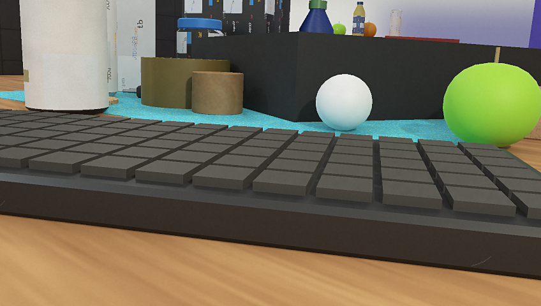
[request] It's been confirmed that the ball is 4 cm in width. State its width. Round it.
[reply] It's 4 cm, as stated.
